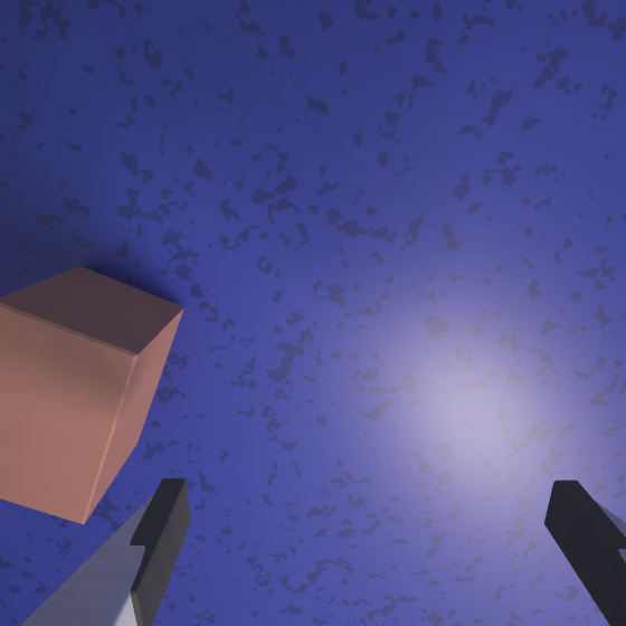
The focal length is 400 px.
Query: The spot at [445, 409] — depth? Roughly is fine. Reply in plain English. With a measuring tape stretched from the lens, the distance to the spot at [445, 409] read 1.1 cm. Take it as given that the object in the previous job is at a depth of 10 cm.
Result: About 14 cm, going by the photo. Is 1.1 cm a typo?
